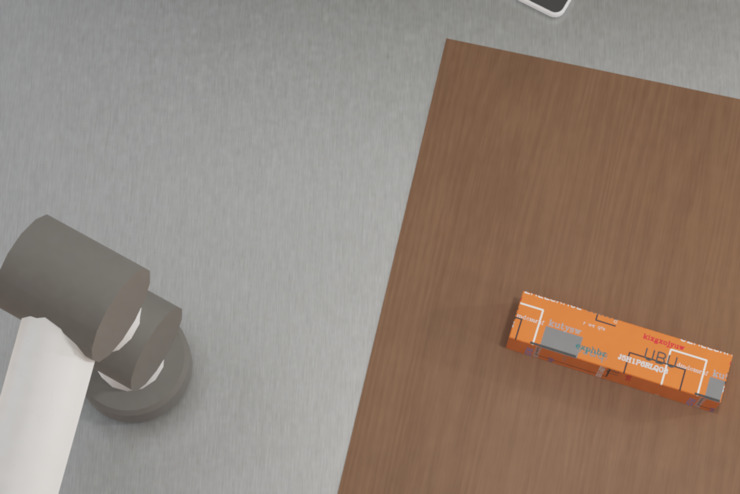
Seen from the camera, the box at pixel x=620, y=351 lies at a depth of 1.47m.
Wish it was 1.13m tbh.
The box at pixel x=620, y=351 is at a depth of 1.47m.
